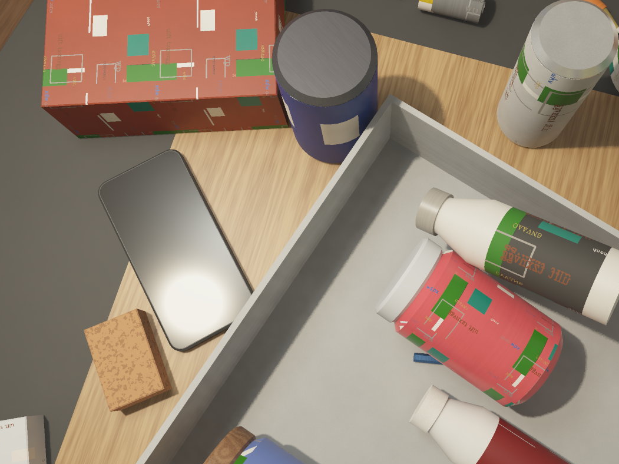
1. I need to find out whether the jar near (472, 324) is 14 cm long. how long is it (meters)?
0.115 metres
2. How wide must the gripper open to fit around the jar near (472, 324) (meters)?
0.064 metres
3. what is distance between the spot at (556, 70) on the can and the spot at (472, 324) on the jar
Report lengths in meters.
0.162 metres
